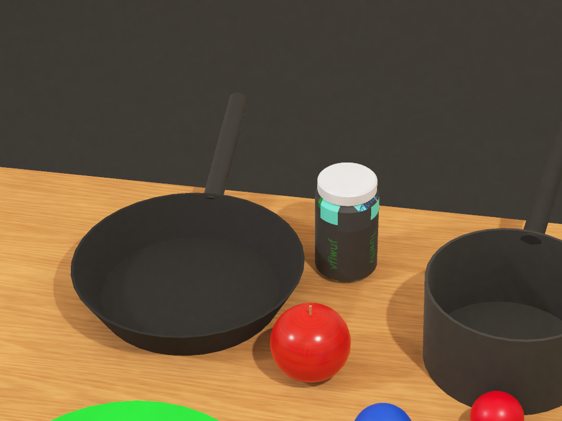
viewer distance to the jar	1.38 metres
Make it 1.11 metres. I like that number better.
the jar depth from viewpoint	1.38 metres
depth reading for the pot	1.4 metres
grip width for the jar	0.07 metres
